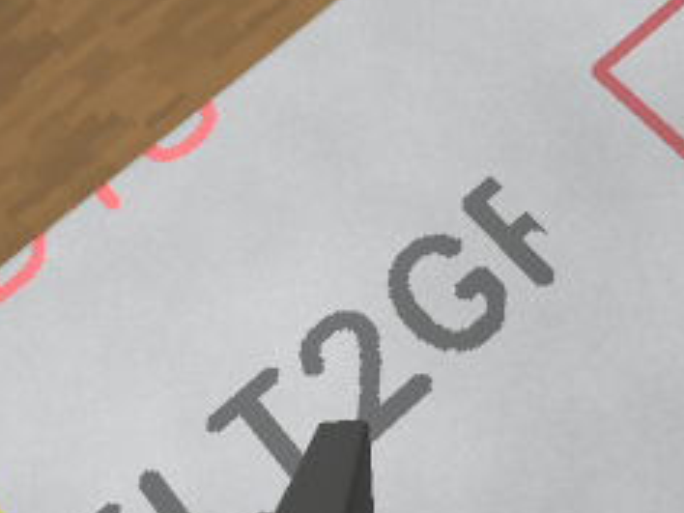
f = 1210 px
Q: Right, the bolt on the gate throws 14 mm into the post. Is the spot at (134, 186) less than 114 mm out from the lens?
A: nope
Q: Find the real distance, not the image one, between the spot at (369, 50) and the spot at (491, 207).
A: They're about 32 mm apart.
